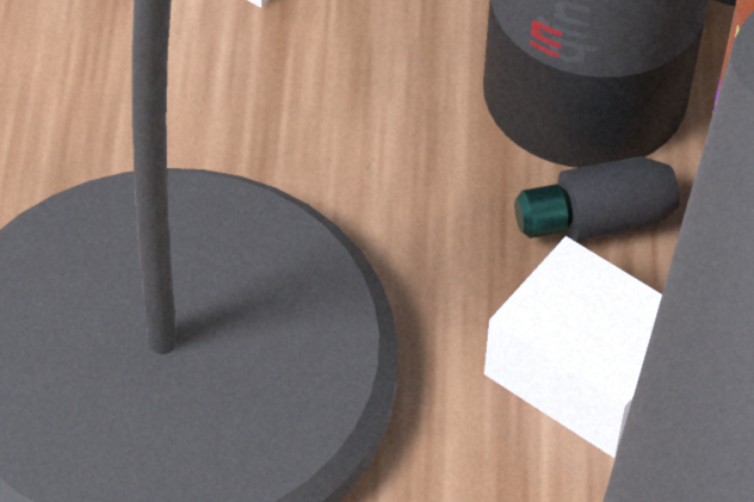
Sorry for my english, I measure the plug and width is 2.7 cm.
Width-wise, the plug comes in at 2.7 cm.
